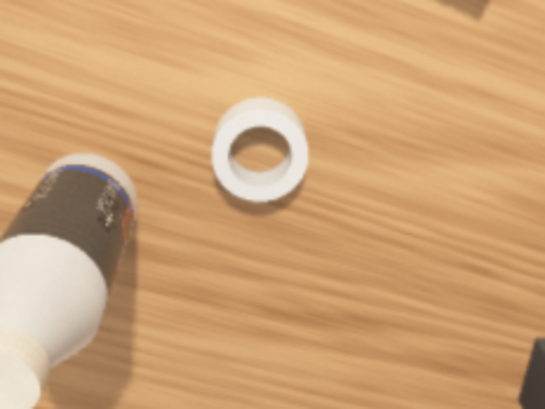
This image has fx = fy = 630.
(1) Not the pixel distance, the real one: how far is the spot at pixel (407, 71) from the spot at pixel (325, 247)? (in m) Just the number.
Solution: 0.105
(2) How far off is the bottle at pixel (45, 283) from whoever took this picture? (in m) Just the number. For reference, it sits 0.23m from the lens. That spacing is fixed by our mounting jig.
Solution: 0.23
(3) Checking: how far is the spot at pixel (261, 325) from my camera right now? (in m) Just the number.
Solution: 0.377
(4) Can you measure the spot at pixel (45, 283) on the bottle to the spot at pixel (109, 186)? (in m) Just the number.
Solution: 0.086
